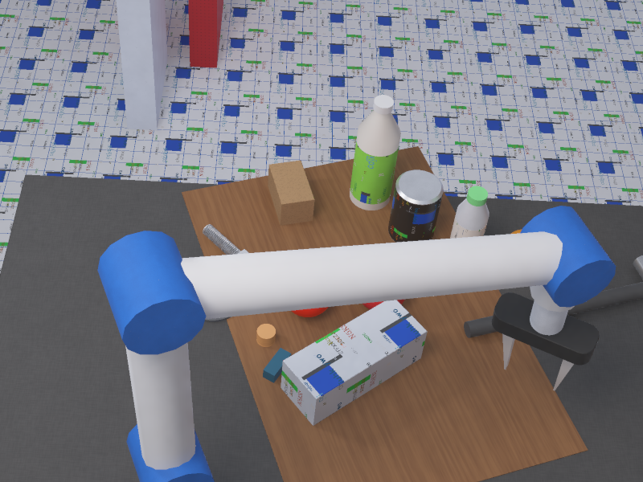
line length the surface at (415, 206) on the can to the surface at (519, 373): 0.293 m
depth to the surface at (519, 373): 1.607 m
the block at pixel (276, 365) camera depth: 1.563 m
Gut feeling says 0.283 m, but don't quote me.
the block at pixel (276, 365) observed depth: 1.563 m
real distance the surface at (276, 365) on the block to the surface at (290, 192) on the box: 0.311 m
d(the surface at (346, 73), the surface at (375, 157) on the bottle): 1.727 m
